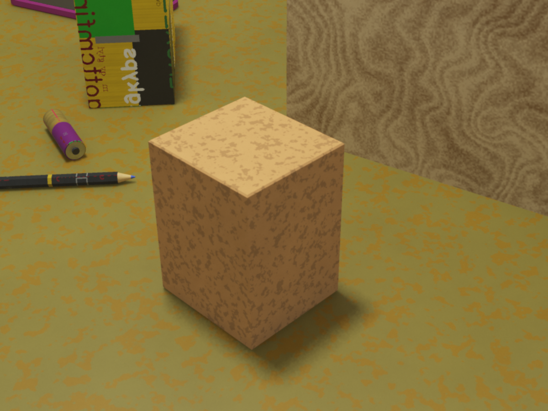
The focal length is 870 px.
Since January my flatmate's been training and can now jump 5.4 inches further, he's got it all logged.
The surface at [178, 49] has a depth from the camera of 28 inches.
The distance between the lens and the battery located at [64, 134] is 22.4 inches.
